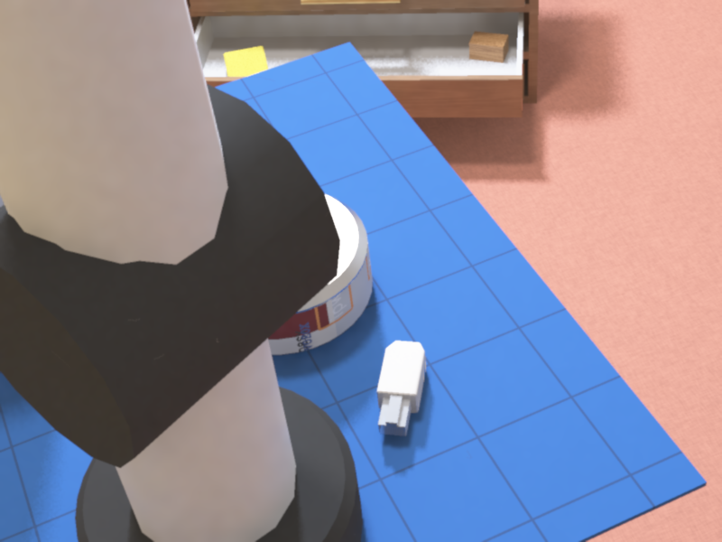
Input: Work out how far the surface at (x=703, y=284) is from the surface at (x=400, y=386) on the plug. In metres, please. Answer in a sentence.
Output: That's roughly 1.345m.
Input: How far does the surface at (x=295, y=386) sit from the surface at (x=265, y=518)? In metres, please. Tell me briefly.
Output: approx 0.107m
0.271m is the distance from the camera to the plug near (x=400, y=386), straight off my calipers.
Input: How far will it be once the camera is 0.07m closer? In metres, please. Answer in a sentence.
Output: It works out to 0.201m.
